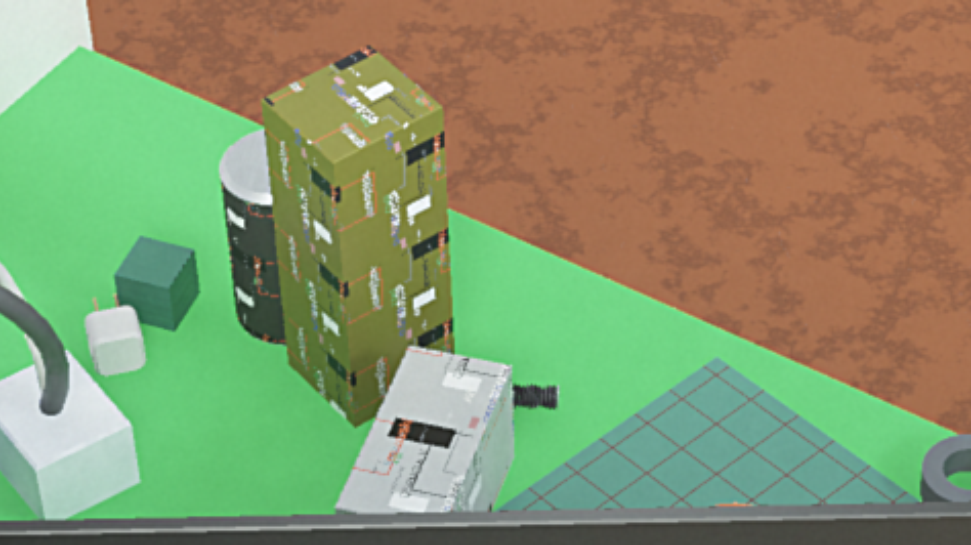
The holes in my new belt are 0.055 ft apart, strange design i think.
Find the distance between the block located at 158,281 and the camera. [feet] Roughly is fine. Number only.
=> 7
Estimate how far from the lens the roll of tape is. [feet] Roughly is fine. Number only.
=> 6
